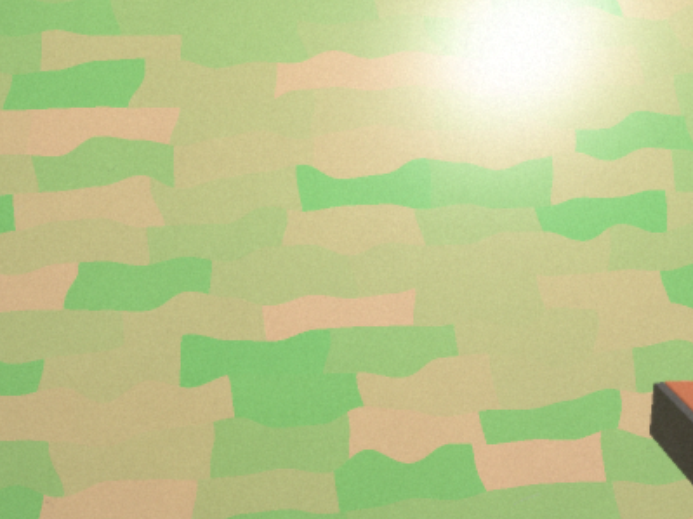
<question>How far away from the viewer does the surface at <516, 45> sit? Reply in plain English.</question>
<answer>Around 9.8 inches.</answer>
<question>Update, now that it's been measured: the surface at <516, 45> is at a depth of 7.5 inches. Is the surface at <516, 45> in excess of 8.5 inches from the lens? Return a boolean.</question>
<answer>false</answer>
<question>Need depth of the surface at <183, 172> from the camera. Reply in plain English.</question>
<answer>6.9 inches from the camera.</answer>
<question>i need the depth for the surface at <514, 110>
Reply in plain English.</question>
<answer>That's 7.4 inches.</answer>
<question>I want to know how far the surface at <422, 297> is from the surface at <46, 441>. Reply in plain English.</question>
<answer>It comes to 3.4 inches.</answer>
